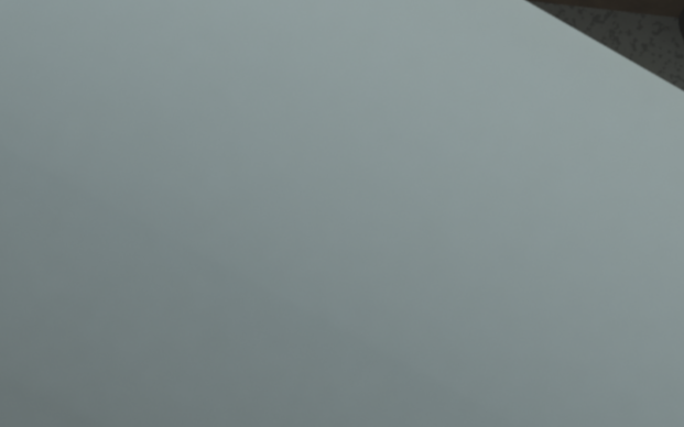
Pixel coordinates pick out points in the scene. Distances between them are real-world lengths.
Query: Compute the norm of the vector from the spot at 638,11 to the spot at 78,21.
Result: around 381 millimeters
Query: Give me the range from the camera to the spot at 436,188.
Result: around 198 millimeters
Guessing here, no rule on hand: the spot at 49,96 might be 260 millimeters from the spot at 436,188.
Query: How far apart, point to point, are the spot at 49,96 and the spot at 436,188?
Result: around 35 millimeters
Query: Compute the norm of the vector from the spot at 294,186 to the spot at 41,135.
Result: around 23 millimeters
